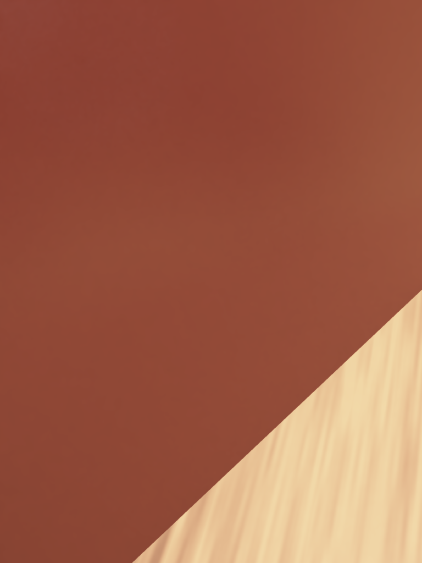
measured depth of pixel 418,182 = 0.358 m
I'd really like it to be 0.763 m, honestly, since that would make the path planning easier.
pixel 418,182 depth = 0.358 m
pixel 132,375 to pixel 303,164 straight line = 0.089 m
